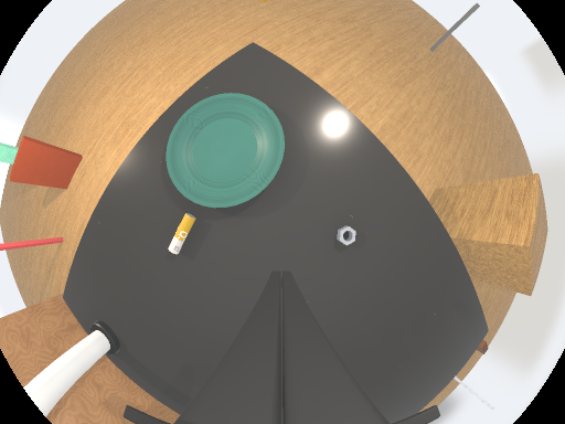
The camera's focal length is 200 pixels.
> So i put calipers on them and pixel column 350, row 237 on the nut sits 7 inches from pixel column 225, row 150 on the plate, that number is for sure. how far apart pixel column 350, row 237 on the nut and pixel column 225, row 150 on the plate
You said it's 7 inches.
